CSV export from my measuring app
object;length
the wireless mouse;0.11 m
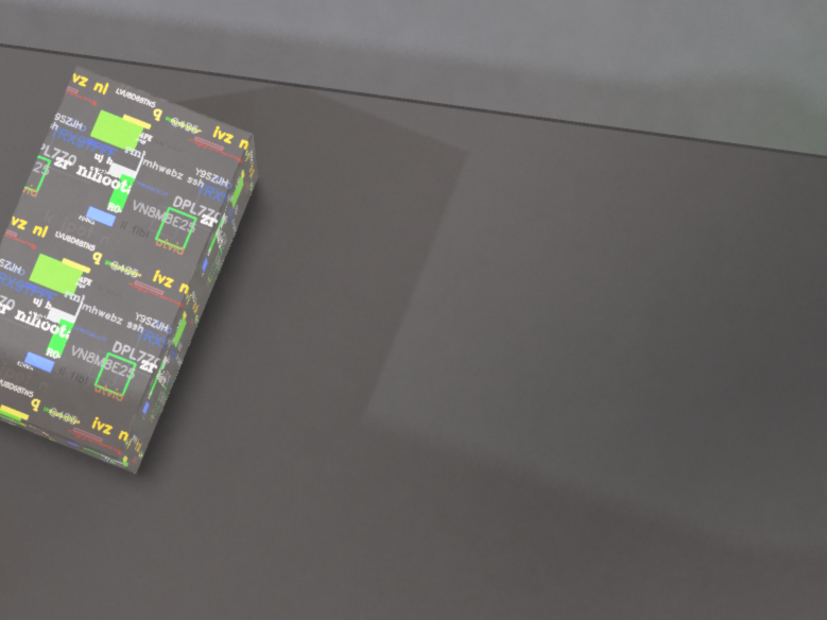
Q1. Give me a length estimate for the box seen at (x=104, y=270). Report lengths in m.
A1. I'd put the box seen at (x=104, y=270) at 0.13 m.

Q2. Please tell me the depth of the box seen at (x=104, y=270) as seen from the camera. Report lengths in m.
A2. Maybe 0.665 m.

